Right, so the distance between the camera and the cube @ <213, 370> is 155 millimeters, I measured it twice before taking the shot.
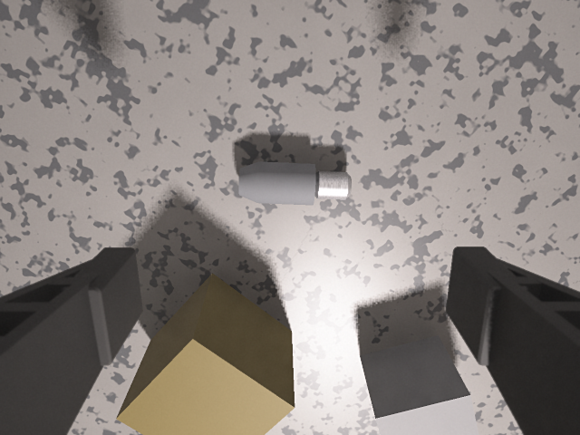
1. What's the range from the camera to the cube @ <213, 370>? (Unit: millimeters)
155 millimeters
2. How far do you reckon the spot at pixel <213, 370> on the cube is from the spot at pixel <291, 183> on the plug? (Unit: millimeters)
72 millimeters
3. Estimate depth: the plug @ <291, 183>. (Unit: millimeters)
163 millimeters
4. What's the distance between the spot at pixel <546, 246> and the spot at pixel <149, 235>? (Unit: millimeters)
170 millimeters
